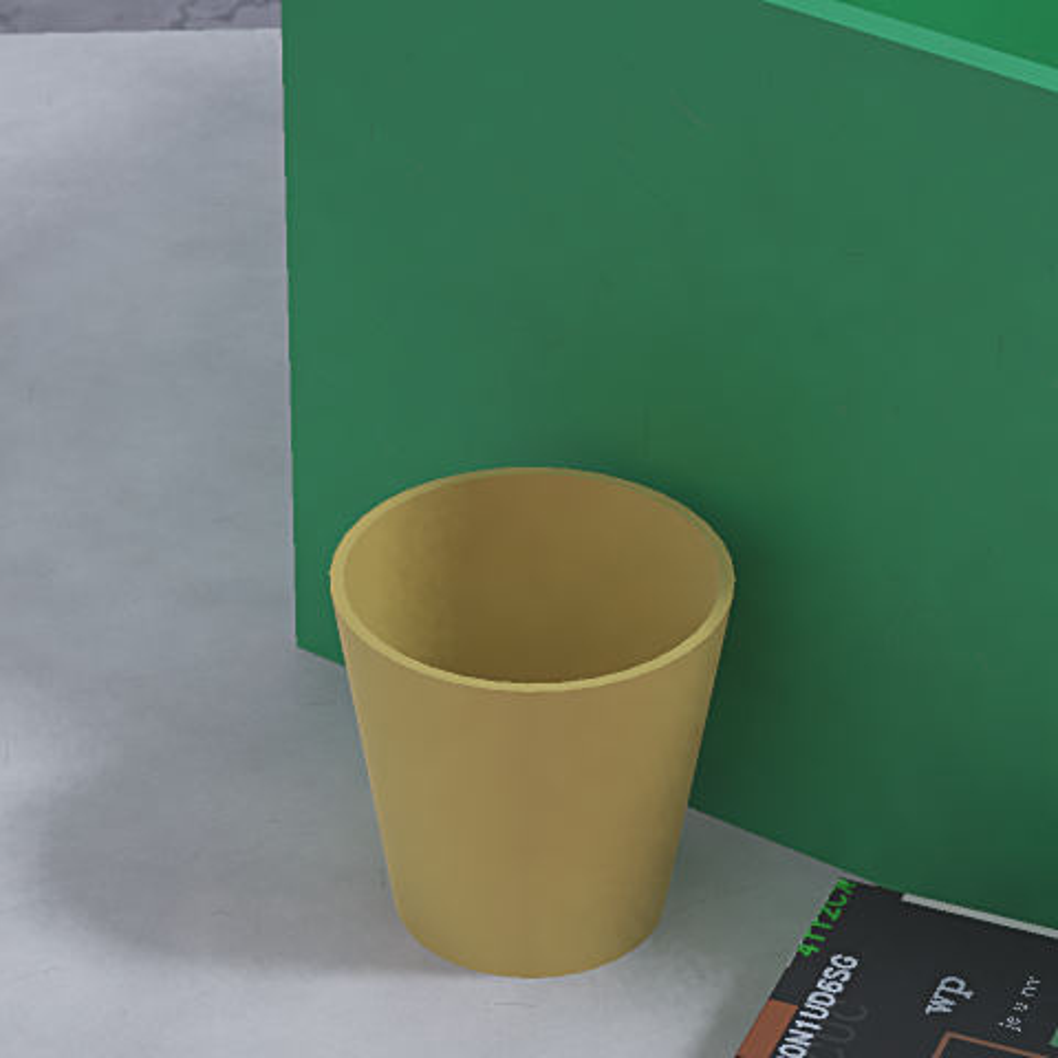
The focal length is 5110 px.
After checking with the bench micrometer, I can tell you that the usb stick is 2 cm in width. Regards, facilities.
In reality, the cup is 8 cm wide.
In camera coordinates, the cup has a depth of 113 cm.
